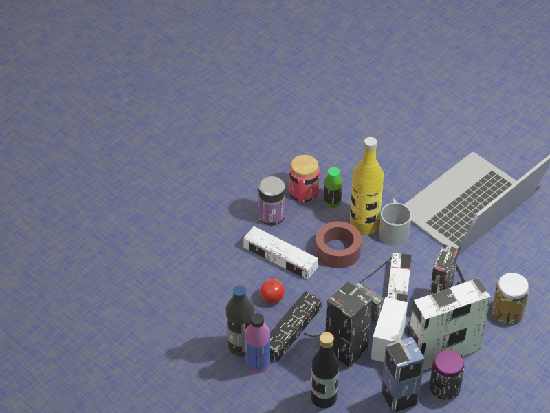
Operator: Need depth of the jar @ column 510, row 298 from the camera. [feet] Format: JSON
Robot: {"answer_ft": 10.2}
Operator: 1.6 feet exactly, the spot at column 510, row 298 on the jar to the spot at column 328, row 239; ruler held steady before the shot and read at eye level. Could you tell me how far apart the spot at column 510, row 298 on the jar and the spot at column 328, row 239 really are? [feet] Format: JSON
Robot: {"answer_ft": 1.6}
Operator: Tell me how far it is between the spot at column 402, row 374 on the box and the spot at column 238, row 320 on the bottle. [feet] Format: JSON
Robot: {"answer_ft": 1.3}
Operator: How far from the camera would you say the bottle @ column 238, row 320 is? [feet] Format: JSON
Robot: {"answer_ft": 9.7}
